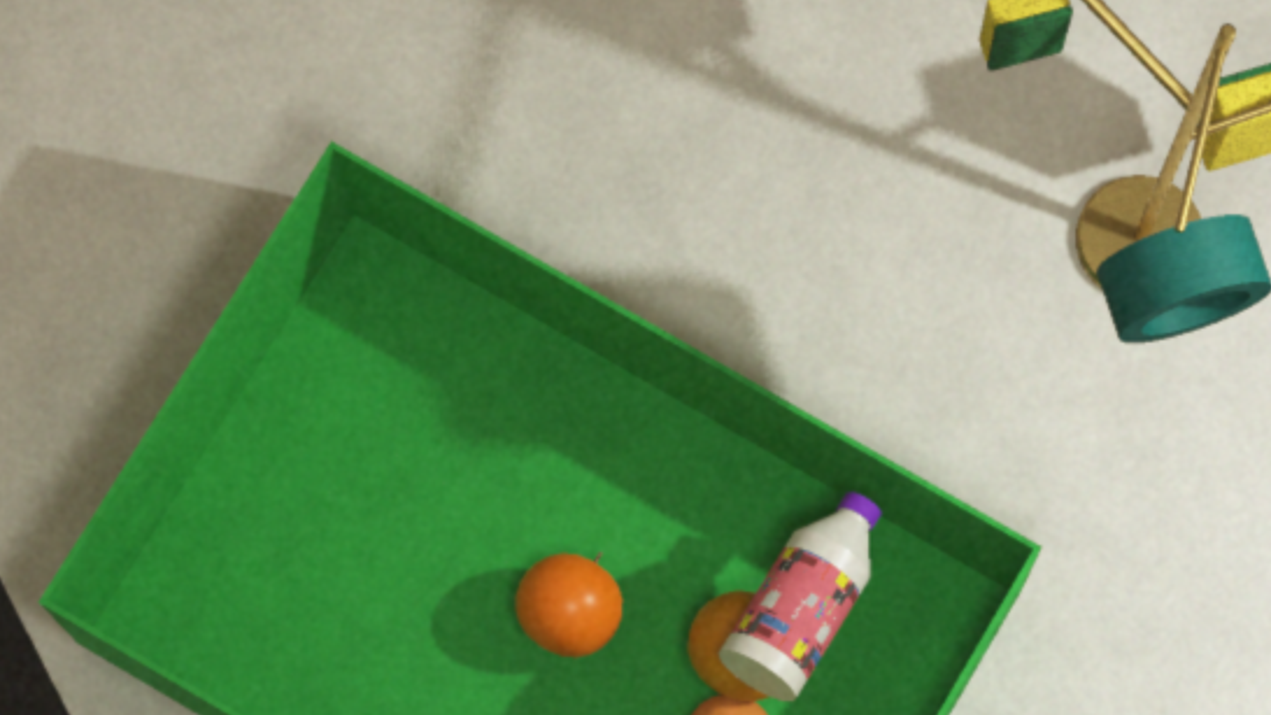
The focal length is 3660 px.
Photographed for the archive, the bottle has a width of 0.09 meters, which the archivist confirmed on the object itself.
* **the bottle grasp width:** 0.09 meters
